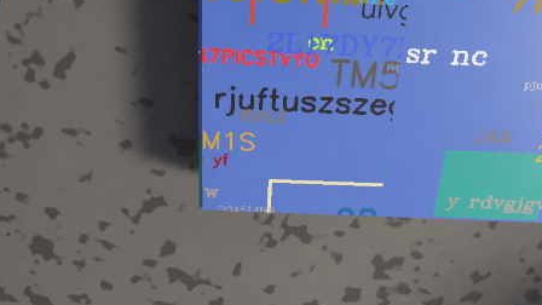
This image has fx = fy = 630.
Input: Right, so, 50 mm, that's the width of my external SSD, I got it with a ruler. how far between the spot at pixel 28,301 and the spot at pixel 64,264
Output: 21 mm
